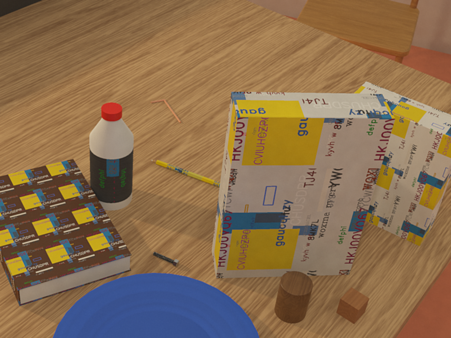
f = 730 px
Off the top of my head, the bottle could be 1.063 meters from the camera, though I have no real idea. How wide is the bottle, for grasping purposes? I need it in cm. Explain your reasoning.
Depth: about 109.0 cm
Edges: (90, 156), (133, 156)
Apparent size = 133 - 90 = 43 px
True size = depth * apparent size / focal length = 109.0 * 43 / 730 = 6.4 cm
